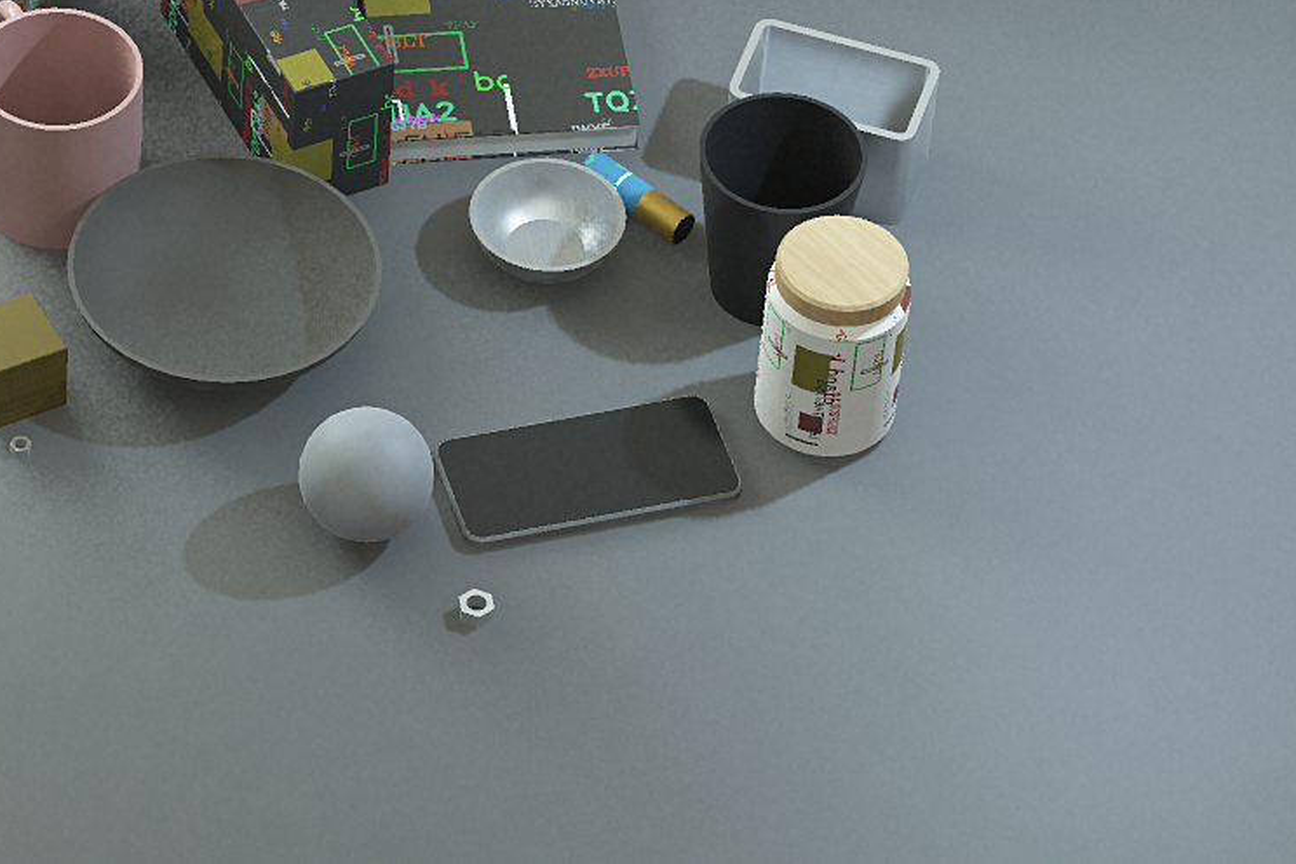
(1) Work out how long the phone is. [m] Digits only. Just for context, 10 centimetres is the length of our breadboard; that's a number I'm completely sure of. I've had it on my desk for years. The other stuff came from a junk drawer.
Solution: 0.14
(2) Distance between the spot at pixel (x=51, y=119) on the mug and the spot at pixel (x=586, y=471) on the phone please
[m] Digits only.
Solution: 0.36
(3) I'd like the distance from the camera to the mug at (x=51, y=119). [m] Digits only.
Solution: 3.64
